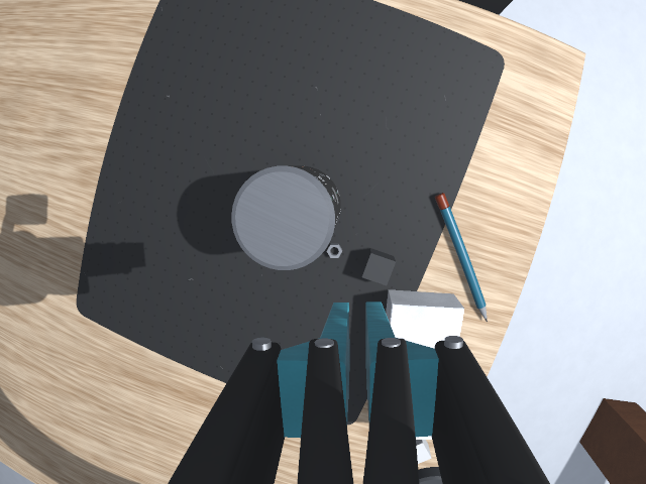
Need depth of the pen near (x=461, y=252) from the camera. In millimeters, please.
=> 374mm
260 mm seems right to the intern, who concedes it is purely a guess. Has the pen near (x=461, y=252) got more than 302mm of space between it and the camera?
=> yes
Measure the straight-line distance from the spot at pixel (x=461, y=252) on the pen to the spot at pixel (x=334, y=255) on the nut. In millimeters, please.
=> 122mm
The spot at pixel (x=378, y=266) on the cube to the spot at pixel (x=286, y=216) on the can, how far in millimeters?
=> 123mm
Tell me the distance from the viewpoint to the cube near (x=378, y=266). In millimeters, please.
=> 368mm
